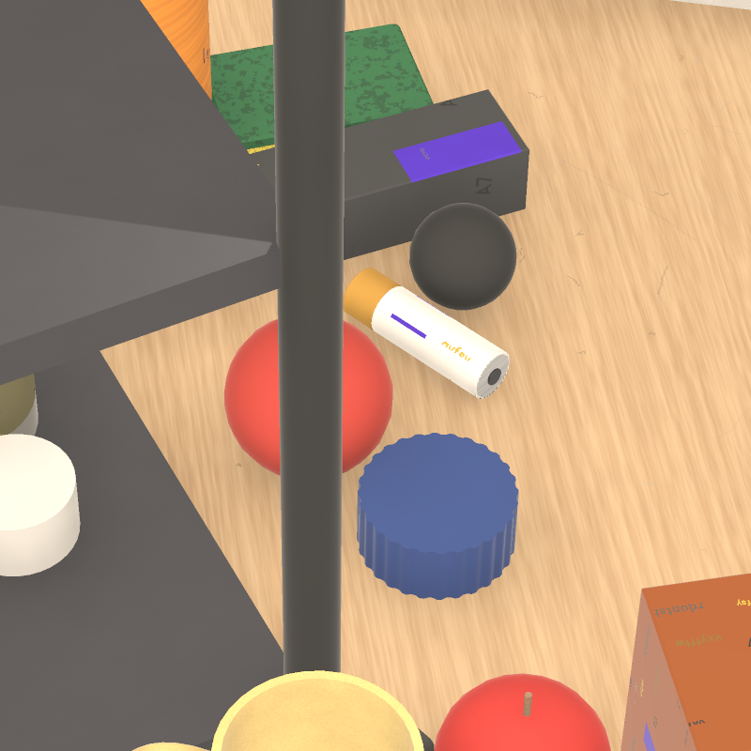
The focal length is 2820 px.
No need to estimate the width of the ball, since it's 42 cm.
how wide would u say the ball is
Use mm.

I think there's been a mix-up: it looks like 42 millimeters, not 42 cm.

